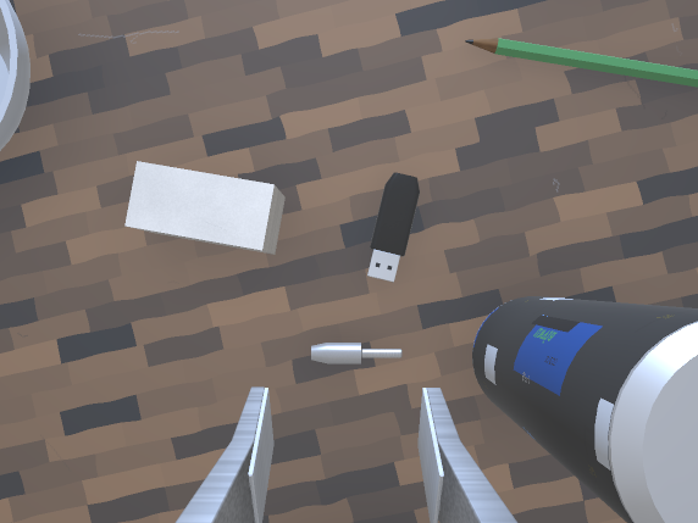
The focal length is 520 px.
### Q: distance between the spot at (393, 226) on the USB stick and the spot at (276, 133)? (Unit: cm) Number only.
6.9

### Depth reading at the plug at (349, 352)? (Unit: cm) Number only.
22.6

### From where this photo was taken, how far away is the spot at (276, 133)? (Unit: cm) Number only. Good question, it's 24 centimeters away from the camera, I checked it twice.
24

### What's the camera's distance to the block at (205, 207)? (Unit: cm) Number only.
20.8

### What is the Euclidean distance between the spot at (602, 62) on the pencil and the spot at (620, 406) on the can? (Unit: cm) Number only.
18

